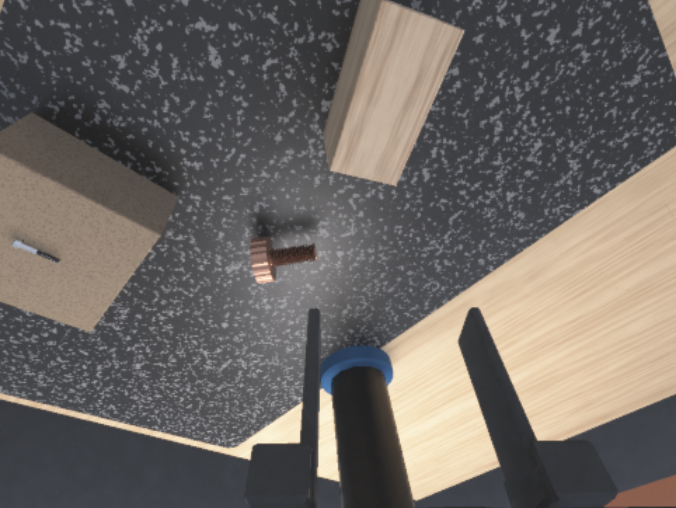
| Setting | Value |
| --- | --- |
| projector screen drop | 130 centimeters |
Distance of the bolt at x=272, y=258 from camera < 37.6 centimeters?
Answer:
Yep.
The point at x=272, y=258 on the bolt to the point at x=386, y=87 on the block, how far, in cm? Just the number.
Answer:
16.1
